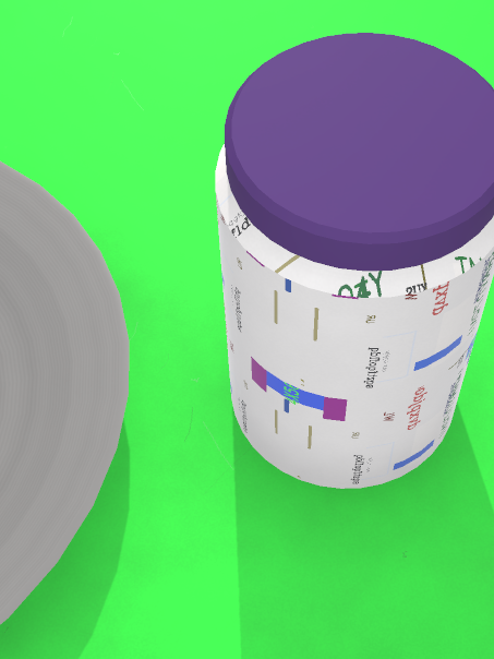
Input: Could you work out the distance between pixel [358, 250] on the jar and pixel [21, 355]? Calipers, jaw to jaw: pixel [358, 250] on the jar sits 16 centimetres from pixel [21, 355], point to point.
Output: 16 centimetres
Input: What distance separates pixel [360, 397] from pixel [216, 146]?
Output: Roughly 16.9 centimetres
